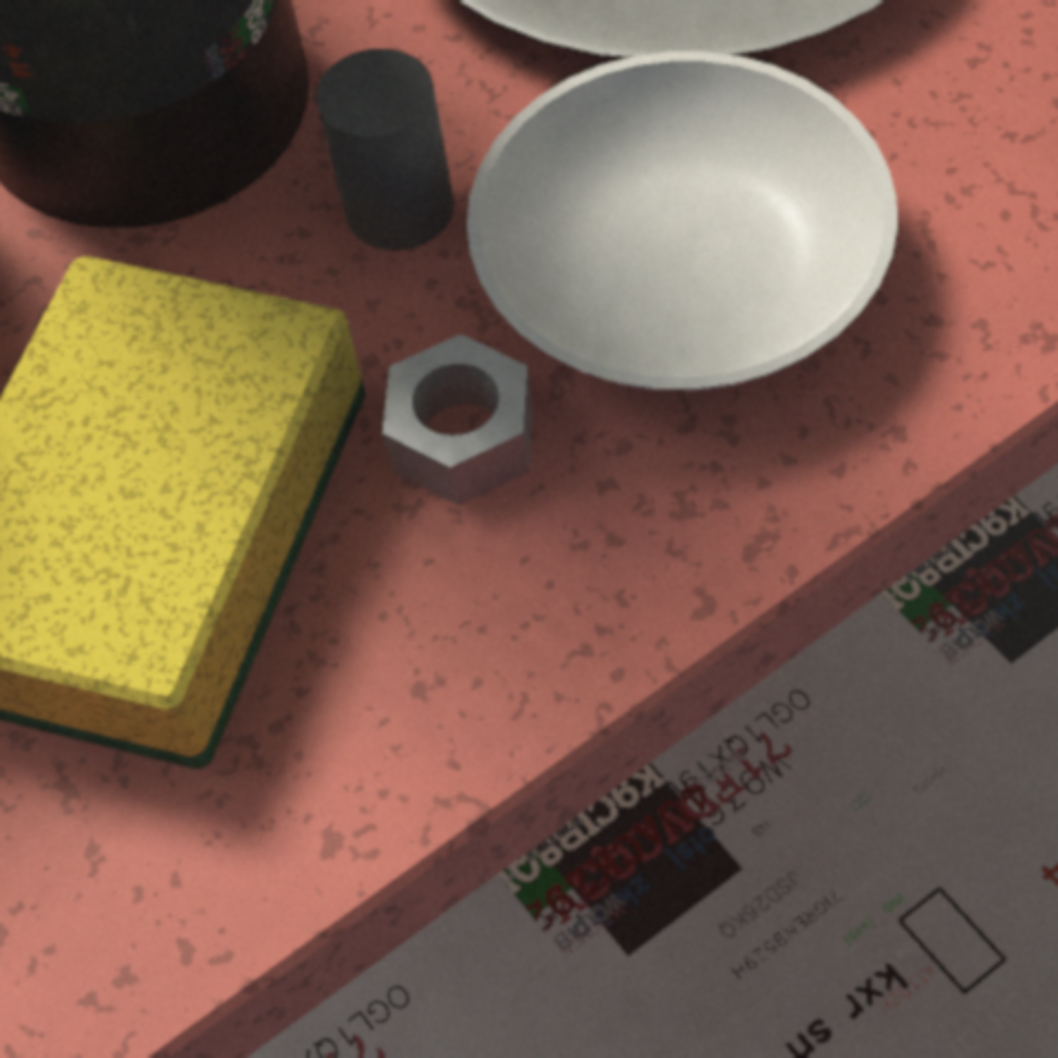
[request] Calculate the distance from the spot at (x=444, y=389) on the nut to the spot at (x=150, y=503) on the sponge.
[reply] 0.078 metres
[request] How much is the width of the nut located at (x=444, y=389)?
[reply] 0.034 metres
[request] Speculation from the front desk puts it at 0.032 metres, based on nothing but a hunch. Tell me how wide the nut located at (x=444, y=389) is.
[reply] 0.034 metres
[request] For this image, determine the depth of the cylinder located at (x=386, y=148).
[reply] 0.514 metres
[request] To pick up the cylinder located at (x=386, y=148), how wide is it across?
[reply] 0.027 metres
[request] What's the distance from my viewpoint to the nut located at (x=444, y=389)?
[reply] 0.514 metres
